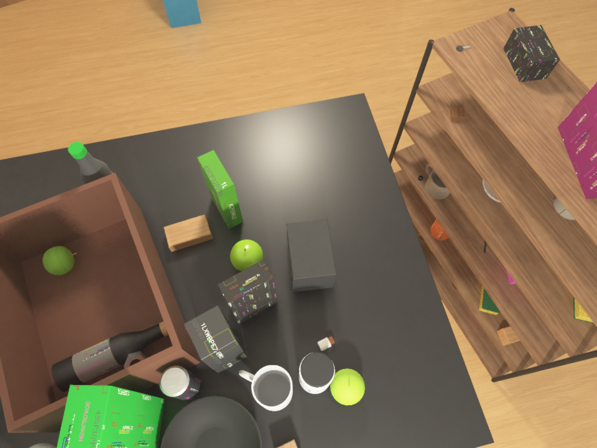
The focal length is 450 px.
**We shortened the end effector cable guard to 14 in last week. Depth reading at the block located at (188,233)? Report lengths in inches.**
40.9 in

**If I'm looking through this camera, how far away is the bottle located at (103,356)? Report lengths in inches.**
35.2 in

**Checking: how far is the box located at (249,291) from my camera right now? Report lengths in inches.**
32.8 in

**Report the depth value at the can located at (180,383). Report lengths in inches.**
31.7 in

